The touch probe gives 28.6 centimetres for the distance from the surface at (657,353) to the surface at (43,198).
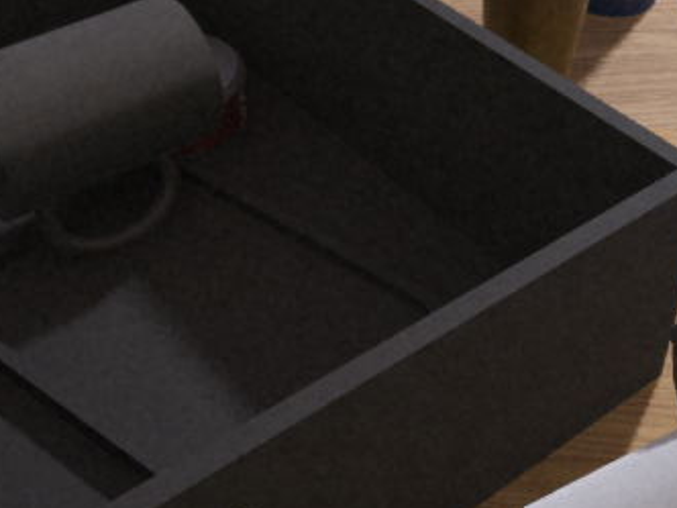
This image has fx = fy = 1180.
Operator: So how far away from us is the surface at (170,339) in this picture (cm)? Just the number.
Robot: 54.7
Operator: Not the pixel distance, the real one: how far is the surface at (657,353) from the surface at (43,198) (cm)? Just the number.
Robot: 28.6
